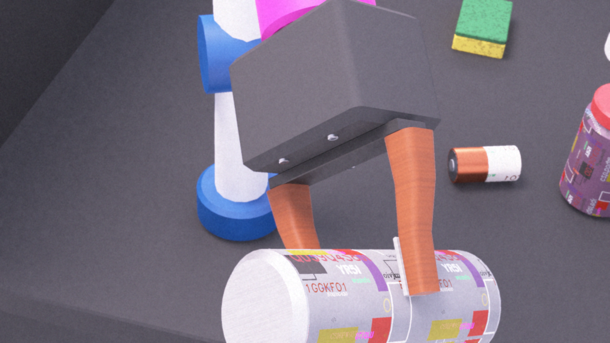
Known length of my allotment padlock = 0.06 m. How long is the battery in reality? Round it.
0.07 m.
